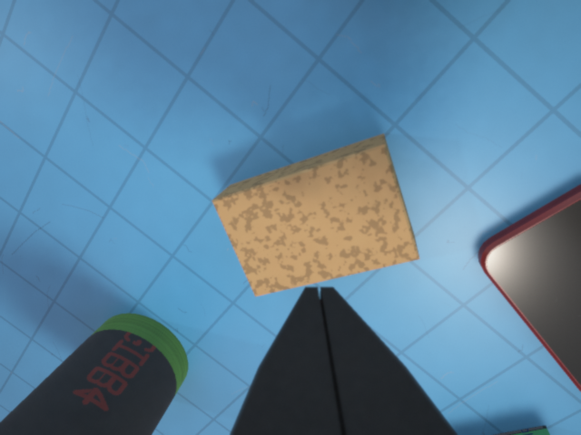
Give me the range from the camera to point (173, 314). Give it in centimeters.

Approximately 21.7 cm.

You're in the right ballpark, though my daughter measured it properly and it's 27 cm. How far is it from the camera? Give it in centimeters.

The depth is 27 cm.

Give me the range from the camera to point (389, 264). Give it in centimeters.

The camera is 19.1 cm from point (389, 264).

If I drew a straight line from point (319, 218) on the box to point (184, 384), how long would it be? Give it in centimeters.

Straight line: 18.8 cm.

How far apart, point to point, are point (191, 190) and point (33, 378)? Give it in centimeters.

Straight line: 23.7 cm.

